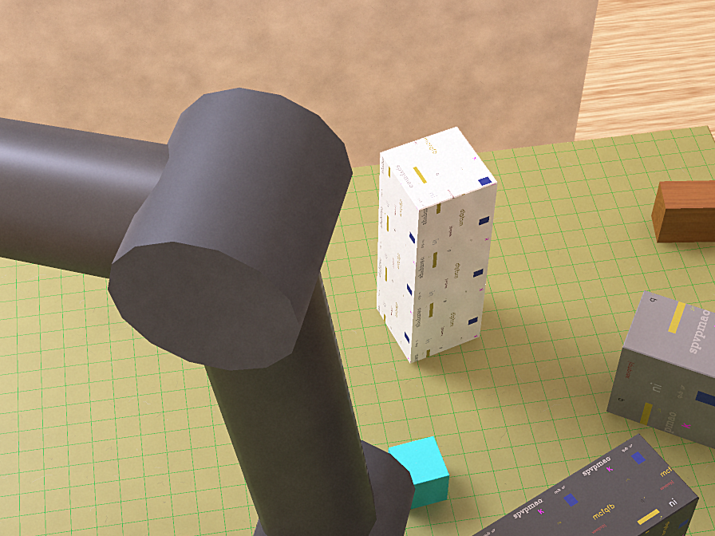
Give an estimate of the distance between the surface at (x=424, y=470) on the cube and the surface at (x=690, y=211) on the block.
The distance is about 35.9 centimeters.

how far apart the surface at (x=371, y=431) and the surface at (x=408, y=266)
approx 14.4 centimeters

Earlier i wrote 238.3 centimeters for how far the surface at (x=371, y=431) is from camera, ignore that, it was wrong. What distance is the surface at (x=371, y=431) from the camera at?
Its depth is about 116.1 centimeters.

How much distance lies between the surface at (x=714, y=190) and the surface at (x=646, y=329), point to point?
Straight line: 21.5 centimeters.

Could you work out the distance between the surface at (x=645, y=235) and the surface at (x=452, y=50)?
About 53.1 centimeters, straight-line.

